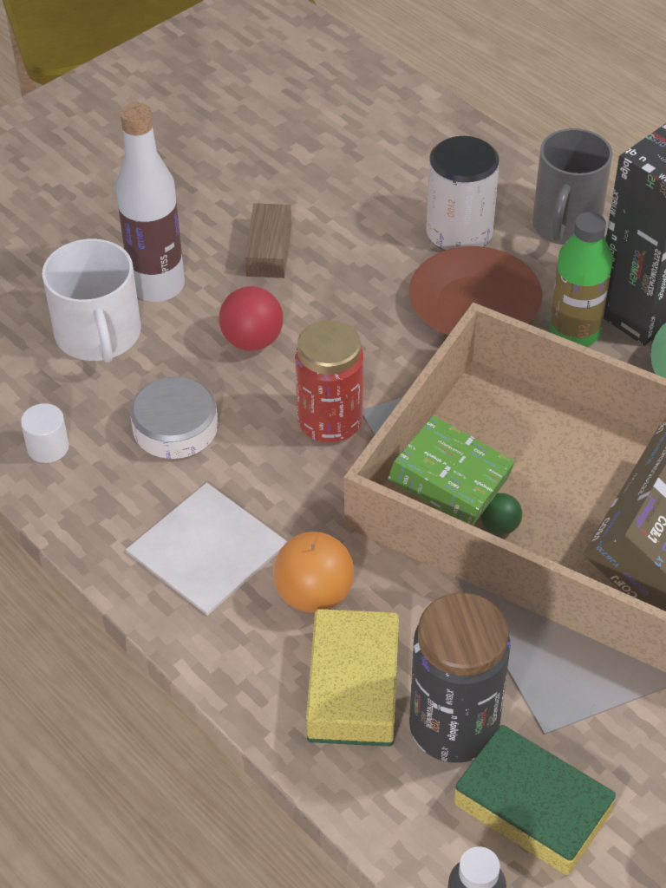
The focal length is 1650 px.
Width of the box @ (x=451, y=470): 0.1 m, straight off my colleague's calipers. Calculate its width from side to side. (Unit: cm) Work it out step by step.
Real size ≈ 10.0 cm, as given
No estimate is needed, so the answer is 10.0 cm.
